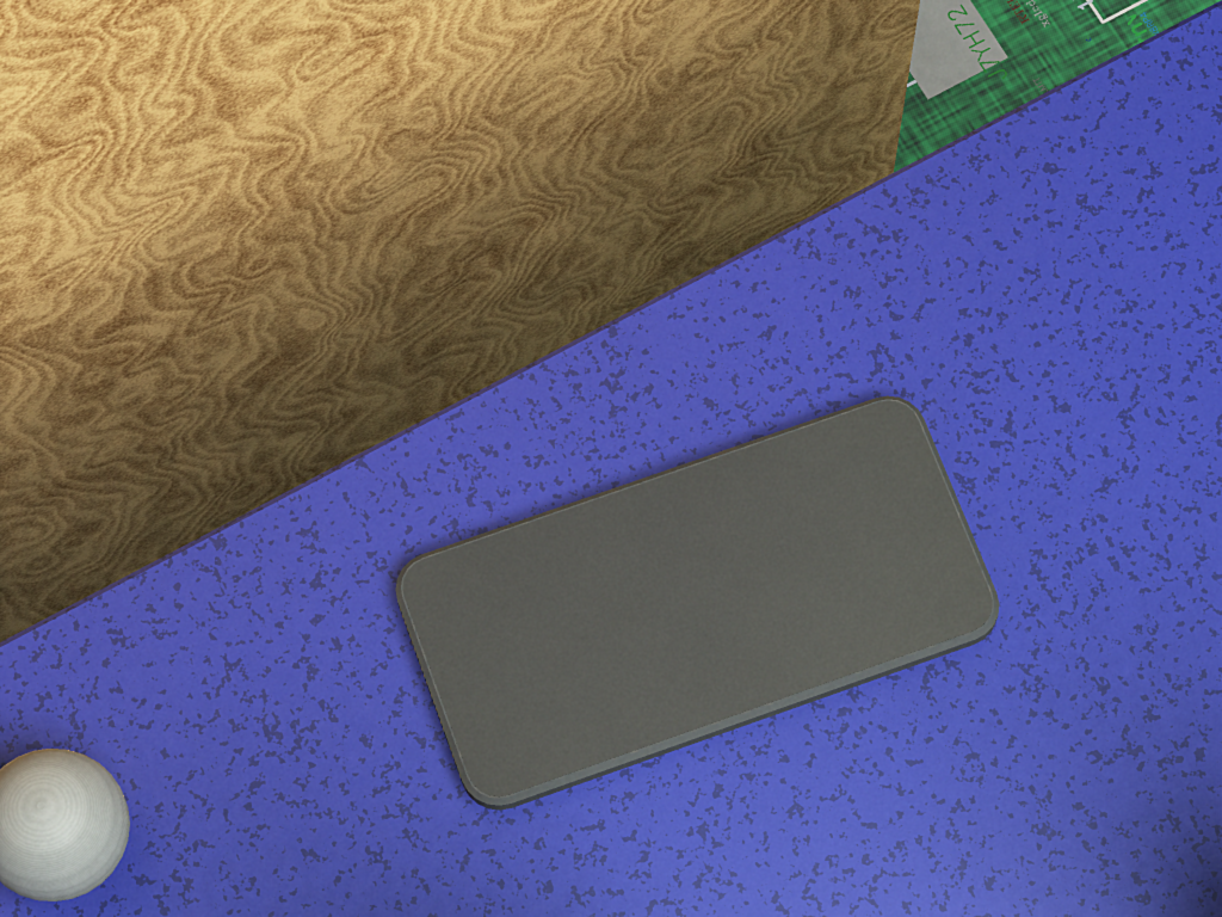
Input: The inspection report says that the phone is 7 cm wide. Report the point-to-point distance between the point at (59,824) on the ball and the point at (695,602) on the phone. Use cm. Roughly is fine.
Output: 17 cm.
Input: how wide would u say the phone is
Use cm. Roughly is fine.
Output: 7 cm.
